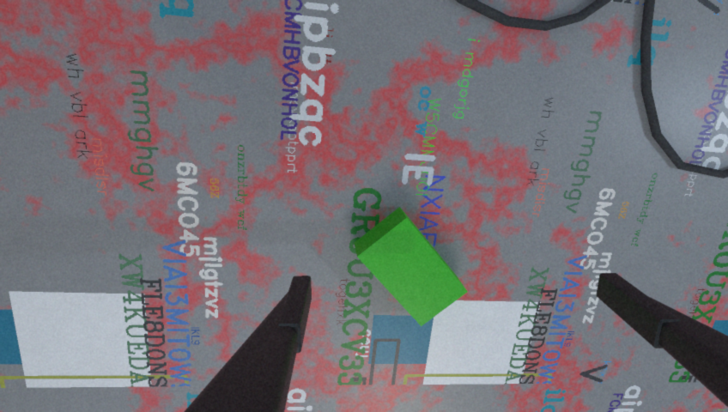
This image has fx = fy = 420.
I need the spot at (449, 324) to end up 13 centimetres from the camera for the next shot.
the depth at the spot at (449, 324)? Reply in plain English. The camera sees the spot at (449, 324) at a depth of 17.7 centimetres.
